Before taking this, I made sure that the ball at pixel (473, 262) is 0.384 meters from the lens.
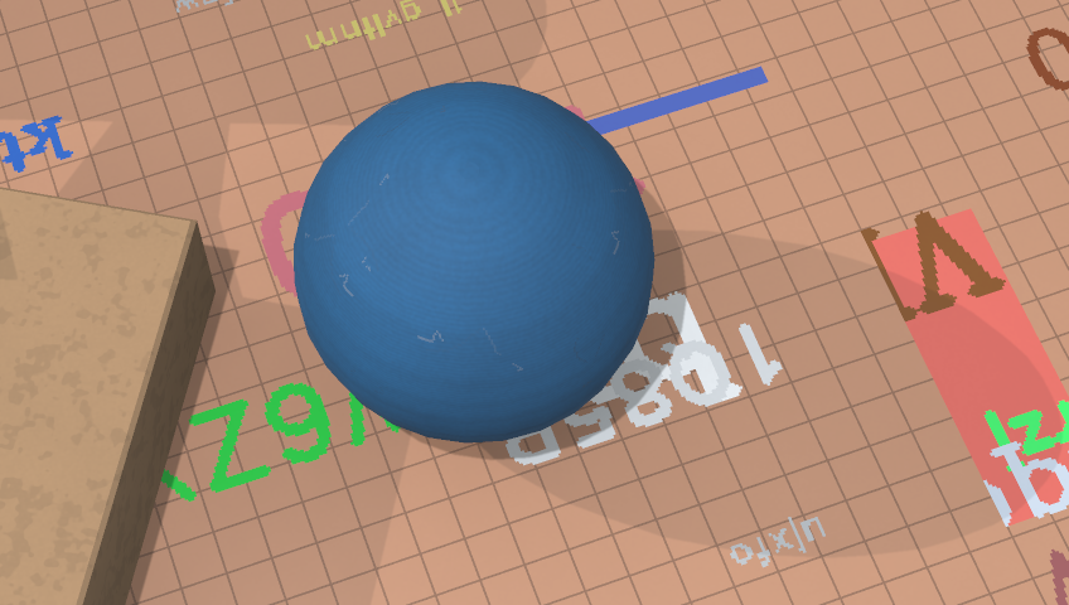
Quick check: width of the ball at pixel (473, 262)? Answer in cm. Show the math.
Depth = 38.4 cm, as given
Opposite edges: (294, 262), (653, 262)
Size in pixels = 653 - 294 = 359 px
Focal length: about 2340 px
True size = depth * size in pixels / focal length = 38.4 * 359 / 2340 = 5.9 cm
